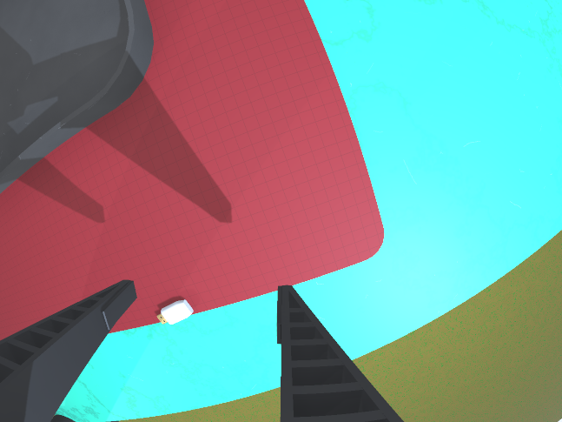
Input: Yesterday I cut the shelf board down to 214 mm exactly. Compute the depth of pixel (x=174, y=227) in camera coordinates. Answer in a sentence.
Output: Pixel (x=174, y=227) has a depth from the camera of 183 mm.
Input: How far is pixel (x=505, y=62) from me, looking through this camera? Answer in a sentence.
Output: Measured from the camera, pixel (x=505, y=62) is 154 mm away.
